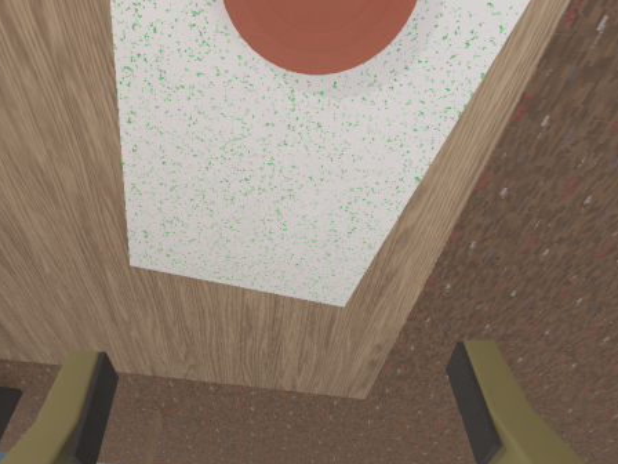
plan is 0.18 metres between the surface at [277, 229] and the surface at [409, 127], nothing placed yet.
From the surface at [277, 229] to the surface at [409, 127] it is 0.197 metres.
